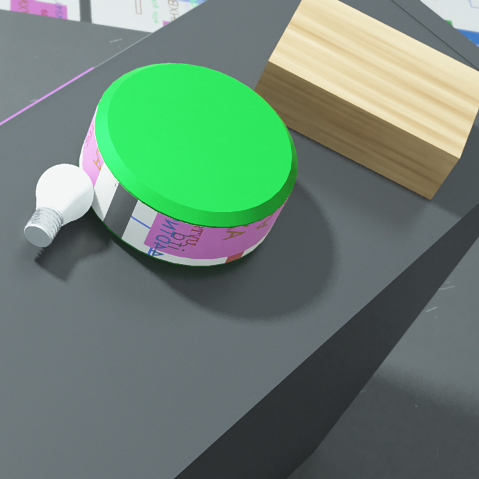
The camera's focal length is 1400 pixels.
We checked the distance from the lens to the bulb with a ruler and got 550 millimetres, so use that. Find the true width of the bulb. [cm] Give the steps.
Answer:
Distance = 55.0 cm, as given
Edges: (36, 200), (83, 214)
Apparent size = √((83 - 36)² + (214 - 200)²) = 49 px
Real size = distance · apparent size / focal length = 55.0 · 49 / 1400 = 1.9 cm
